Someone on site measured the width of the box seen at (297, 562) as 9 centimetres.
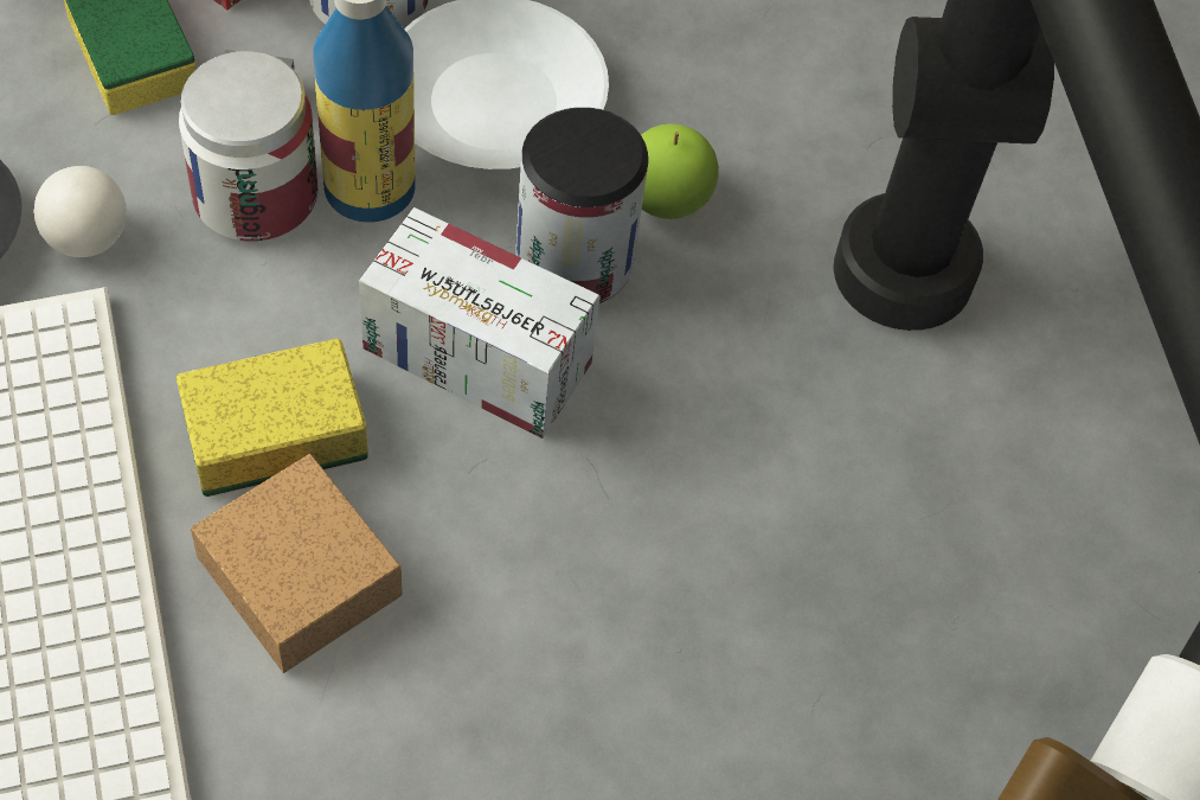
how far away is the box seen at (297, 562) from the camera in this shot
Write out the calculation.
Real span: about 9.0 cm (as stated)
Opposite edges: (232, 603), (361, 518)
Apparent span = sqrt((361 - 232)^2 + (603 - 518)^2) = 154 px
Focal length: about 1920 px
Depth = focal length * real span / apparent span = 1920 * 9.0 / 154 = 112.2 cm
